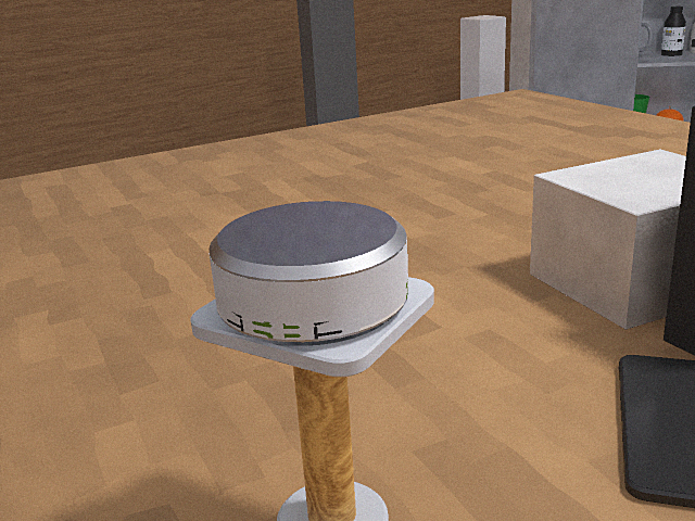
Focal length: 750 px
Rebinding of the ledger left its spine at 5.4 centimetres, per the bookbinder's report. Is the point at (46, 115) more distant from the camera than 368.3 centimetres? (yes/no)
no
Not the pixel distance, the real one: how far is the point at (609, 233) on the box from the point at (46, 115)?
292.9 centimetres
